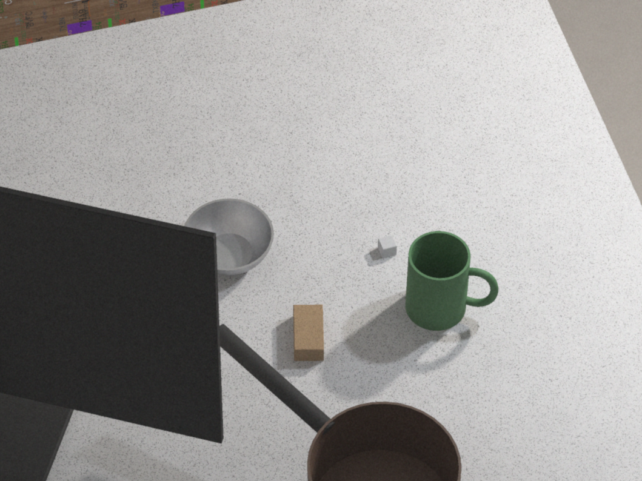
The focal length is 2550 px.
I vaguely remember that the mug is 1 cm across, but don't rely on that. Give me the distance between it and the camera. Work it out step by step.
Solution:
Physical span ≈ 9.0 cm
Edges: (405, 300), (470, 260)
Apparent span = sqrt((470 - 405)^2 + (300 - 260)^2) = 76 px
Depth = focal length * physical span / apparent span = 2550 * 9.0 / 76 = 302.0 cm
